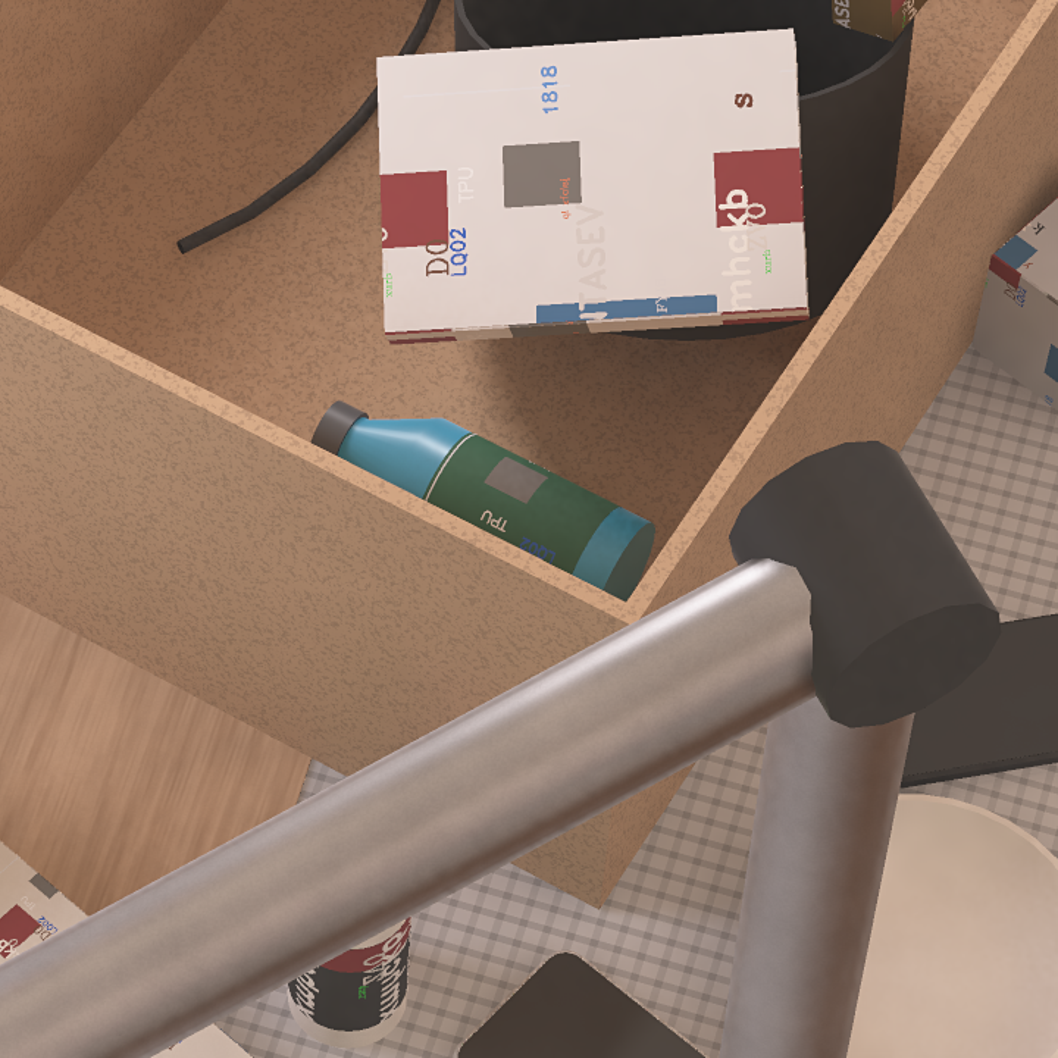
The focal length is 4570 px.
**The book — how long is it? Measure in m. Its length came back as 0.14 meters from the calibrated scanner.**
0.14 meters

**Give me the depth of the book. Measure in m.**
1.52 meters

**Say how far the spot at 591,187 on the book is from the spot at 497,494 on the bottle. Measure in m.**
0.12 meters

